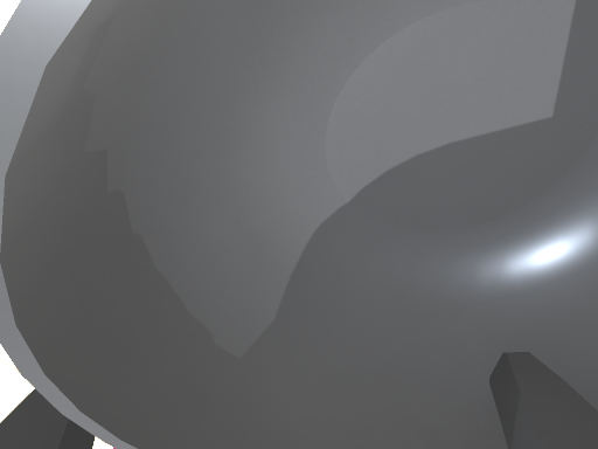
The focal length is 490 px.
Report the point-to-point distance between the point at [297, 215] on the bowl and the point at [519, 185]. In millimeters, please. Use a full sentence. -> The vector from the point at [297, 215] on the bowl to the point at [519, 185] has a length of 49 millimetres.
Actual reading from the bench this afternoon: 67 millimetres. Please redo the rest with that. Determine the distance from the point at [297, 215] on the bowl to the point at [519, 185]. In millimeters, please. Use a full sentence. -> The distance from the point at [297, 215] on the bowl to the point at [519, 185] is 67 millimetres.
